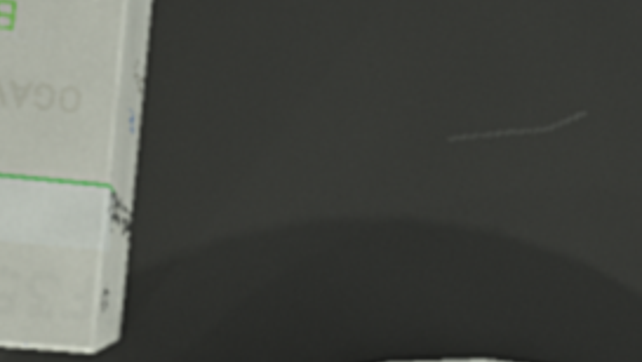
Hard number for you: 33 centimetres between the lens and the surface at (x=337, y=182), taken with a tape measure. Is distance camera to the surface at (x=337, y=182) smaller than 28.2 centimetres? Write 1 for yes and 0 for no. 0
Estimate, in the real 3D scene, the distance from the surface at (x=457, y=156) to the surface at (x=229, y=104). roughly 8 centimetres
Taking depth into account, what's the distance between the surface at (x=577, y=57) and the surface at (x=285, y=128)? roughly 10.7 centimetres
